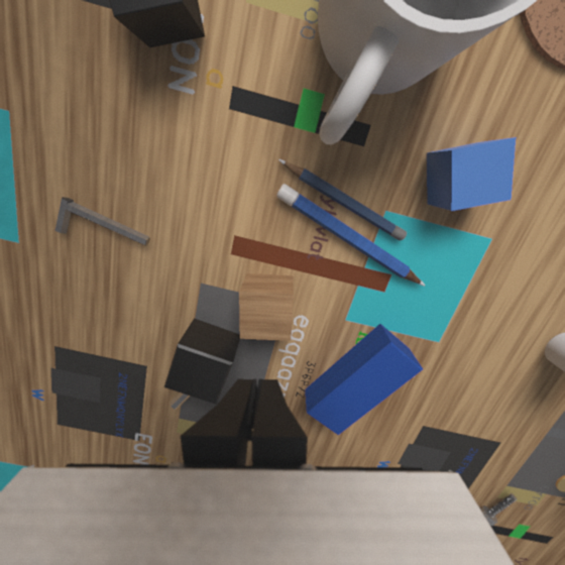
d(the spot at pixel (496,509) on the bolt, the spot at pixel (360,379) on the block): 21.8 cm.
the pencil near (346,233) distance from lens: 18.9 cm.
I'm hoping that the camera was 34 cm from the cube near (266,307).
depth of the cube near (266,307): 18.2 cm.
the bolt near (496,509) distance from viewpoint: 27.8 cm.
